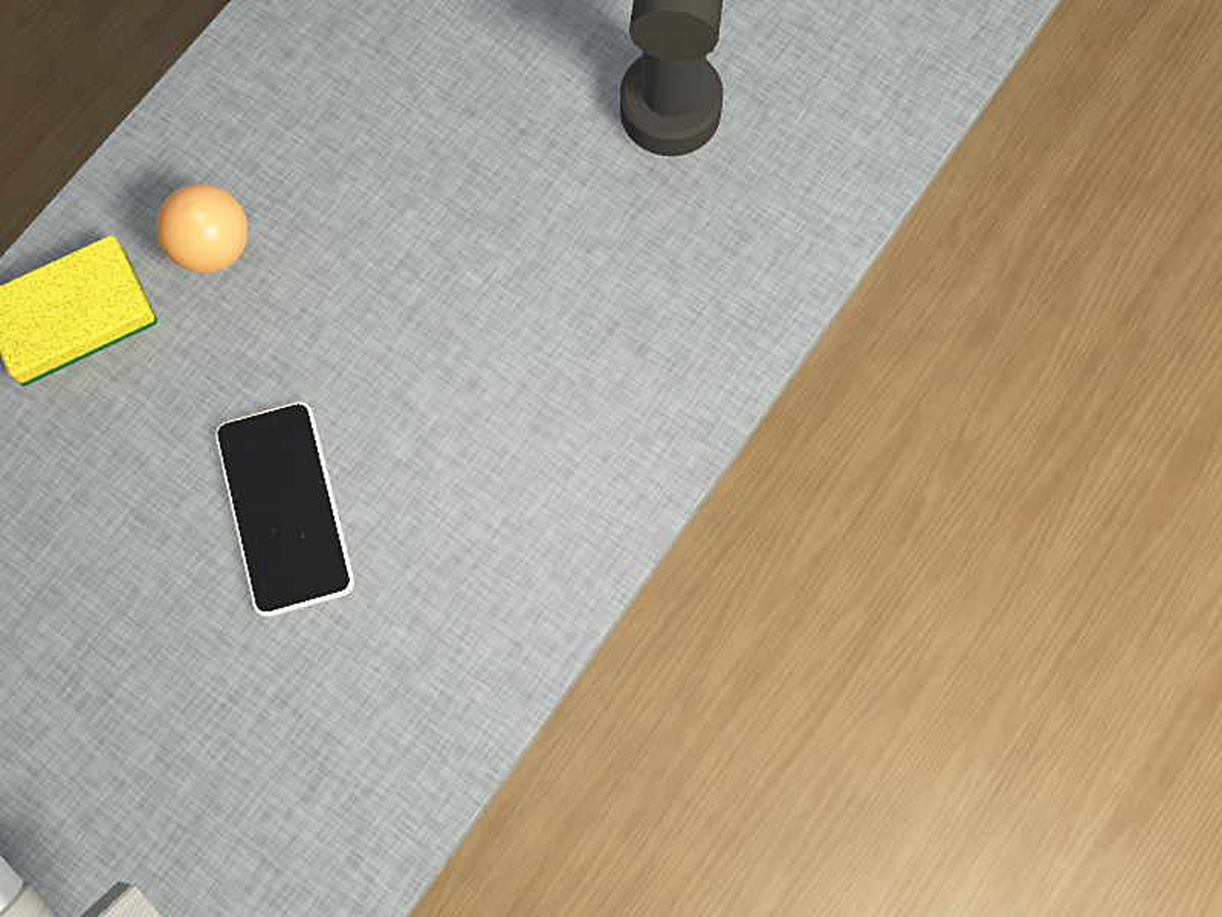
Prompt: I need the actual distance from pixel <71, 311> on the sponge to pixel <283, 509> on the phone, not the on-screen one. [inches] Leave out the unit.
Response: 8.8

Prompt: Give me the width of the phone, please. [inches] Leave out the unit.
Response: 2.9

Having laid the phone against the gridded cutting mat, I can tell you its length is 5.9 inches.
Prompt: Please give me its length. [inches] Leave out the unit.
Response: 5.9

